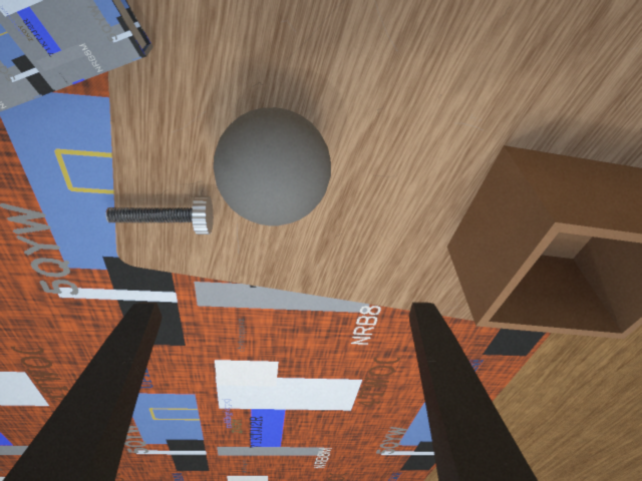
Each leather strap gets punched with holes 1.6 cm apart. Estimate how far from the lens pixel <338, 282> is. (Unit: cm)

32.9

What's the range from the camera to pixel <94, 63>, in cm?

19.4

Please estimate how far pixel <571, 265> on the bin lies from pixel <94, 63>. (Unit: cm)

32.7

